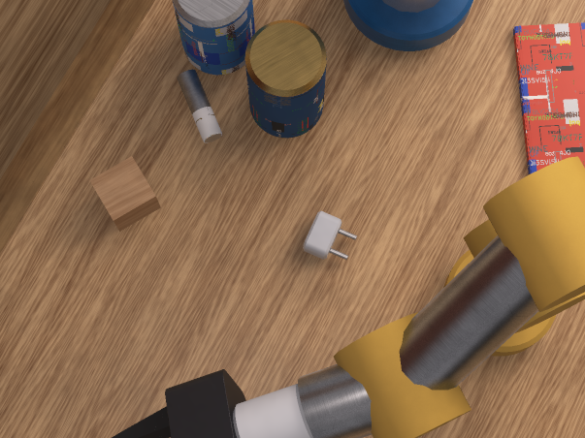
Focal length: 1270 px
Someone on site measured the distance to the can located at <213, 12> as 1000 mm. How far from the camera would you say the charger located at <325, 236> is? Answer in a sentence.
It's 1059 mm away.
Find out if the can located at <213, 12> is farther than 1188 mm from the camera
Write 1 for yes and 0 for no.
0
